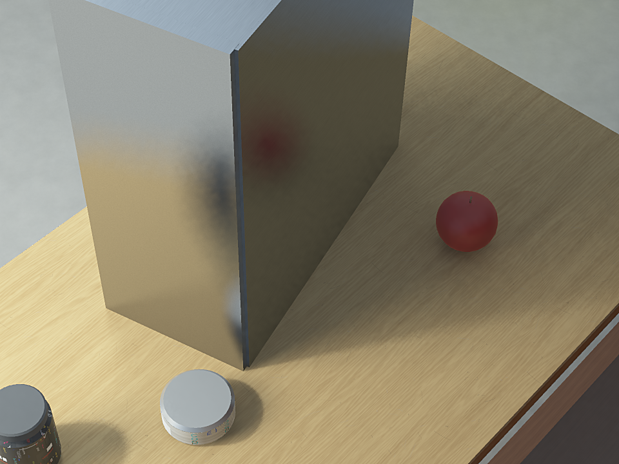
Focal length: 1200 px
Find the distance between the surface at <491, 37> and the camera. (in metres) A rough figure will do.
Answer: 2.92 m
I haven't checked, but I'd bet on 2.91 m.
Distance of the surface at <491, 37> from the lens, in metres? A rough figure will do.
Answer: 2.92 m
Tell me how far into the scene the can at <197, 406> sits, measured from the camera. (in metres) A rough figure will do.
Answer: 1.36 m
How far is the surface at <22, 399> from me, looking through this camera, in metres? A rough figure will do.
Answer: 1.28 m
